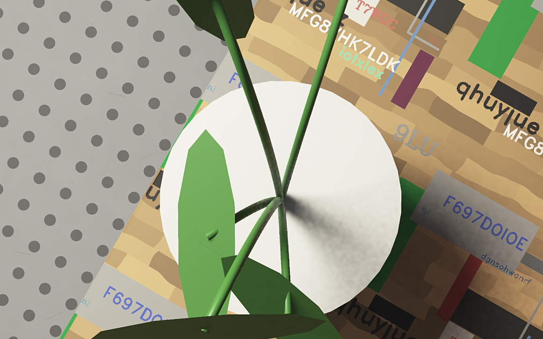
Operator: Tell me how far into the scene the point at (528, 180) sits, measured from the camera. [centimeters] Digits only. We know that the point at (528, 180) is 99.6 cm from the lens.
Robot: 99.6
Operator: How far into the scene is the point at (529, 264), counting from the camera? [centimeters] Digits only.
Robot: 99.1
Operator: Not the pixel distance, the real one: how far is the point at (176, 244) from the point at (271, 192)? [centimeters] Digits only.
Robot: 7.1
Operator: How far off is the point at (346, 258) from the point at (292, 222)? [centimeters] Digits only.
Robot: 4.2
